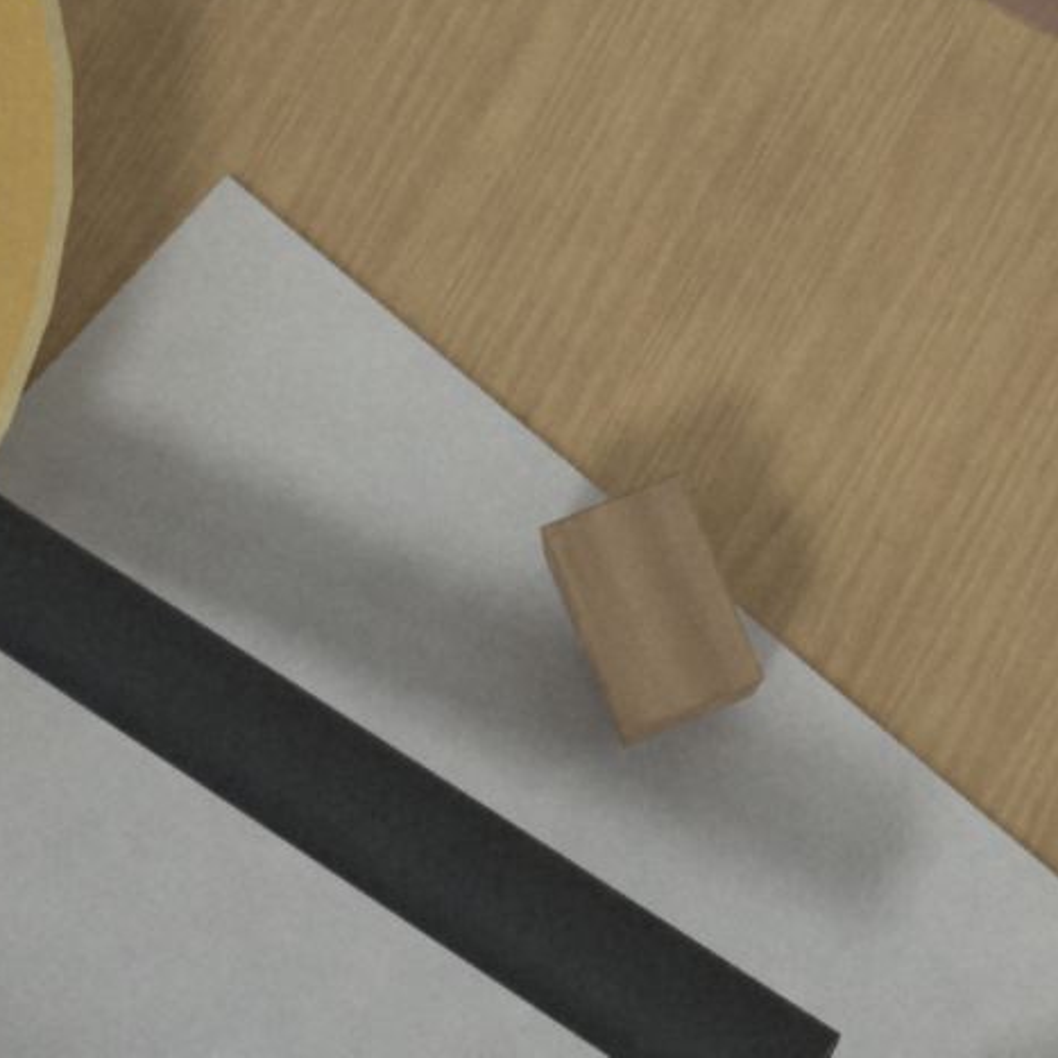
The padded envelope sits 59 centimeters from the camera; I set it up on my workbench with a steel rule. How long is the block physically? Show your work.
Distance from the camera ~ 38.9 cm
Endpoints: (607, 502), (696, 718)
Apparent size = sqrt((696 - 607)**2 + (718 - 502)**2) = 234 px
Focal length ~ 2280 px
Actual size = distance from the camera * apparent size / focal length = 38.9 * 234 / 2280 = 4.0 cm
